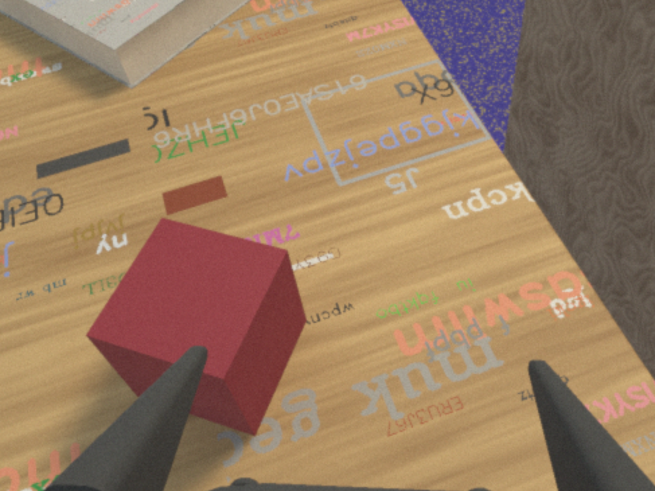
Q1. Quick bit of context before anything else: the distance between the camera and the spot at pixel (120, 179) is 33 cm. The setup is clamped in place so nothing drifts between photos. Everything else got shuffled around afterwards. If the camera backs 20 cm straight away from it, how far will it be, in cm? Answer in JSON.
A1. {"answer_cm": 53}

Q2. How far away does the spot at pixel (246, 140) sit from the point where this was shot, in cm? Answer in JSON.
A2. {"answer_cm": 34}

